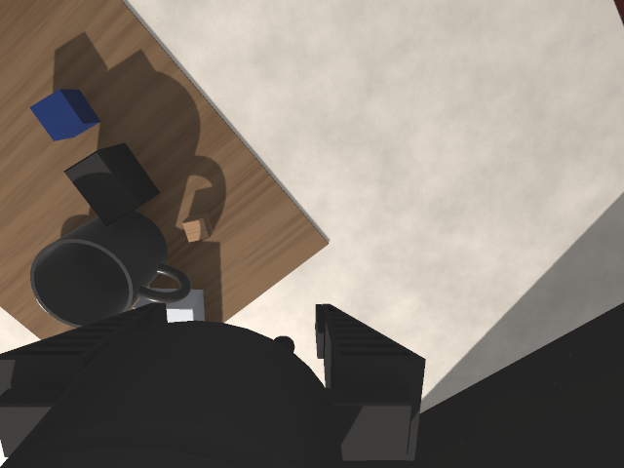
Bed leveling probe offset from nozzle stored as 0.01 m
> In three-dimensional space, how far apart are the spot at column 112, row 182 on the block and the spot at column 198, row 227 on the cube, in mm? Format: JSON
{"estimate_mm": 81}
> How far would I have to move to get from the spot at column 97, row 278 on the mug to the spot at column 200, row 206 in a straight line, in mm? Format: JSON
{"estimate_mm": 123}
